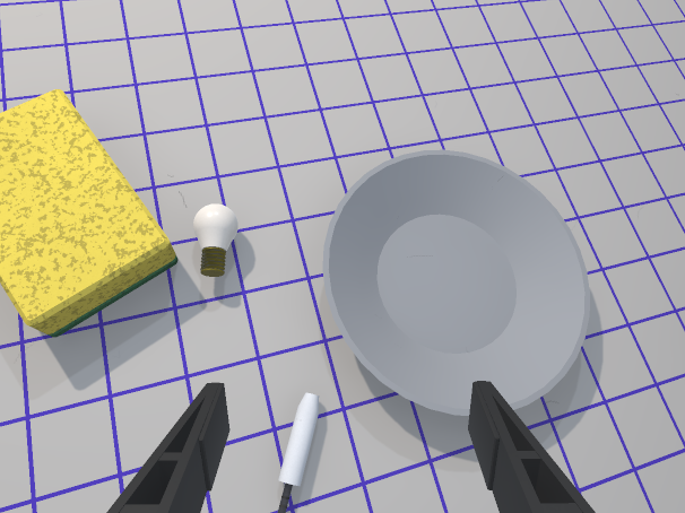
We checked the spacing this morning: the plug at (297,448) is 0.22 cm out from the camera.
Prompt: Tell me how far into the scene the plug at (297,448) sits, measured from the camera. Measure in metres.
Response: I think there's been a mix-up: it looks like 0.219 metres, not 0.22 cm.

